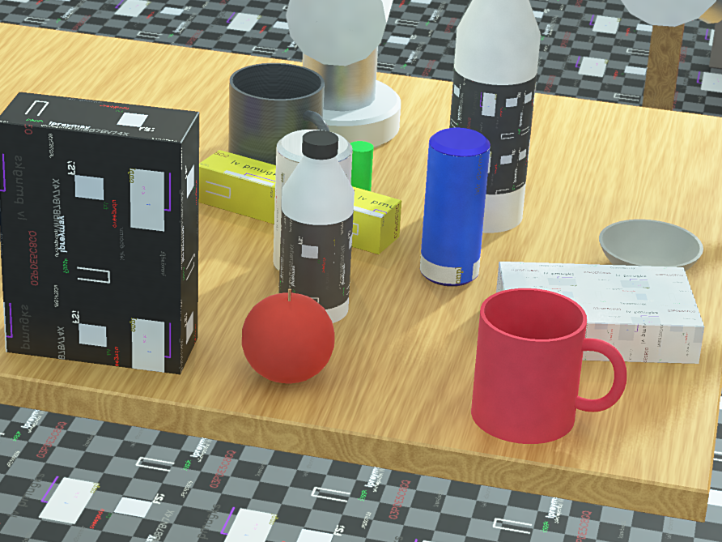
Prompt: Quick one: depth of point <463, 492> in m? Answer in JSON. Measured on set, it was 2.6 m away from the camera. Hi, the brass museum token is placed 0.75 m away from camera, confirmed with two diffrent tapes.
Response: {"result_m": 2.6}

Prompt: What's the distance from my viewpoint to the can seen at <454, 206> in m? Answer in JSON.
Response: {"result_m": 1.67}

